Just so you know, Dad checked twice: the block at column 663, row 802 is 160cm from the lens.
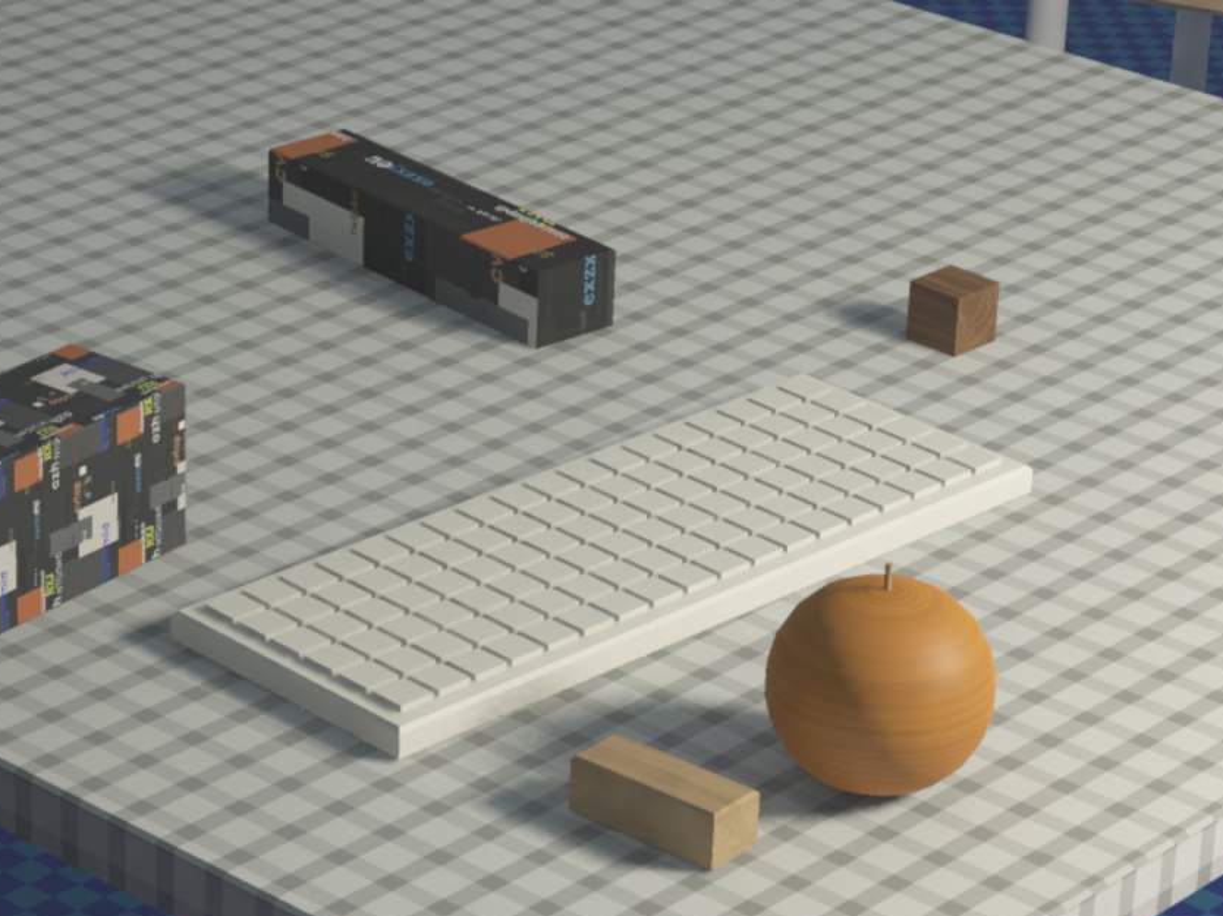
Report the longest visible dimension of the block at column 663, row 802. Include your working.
Distance from the camera ≈ 160.0 cm (from the question)
Endpoints: (570, 763), (756, 840)
Span in the image = sqrt((756 - 570)^2 + (840 - 763)^2) = 201 px
Focal length ≈ 4430 px
Physical span = distance from the camera * span in the image / focal length = 160.0 * 201 / 4430 = 7.3 cm
